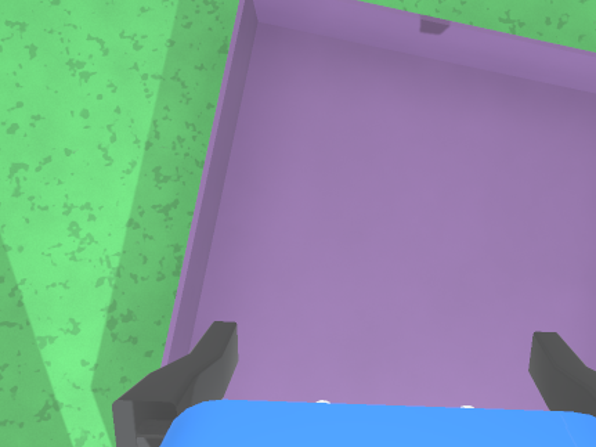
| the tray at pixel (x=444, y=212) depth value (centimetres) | 26.7 |
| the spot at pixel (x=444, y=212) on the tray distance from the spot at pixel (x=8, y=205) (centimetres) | 23.1 |
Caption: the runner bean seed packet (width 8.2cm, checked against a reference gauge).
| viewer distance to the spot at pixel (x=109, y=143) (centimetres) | 27.3 |
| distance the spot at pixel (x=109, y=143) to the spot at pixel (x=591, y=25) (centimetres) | 28.5 |
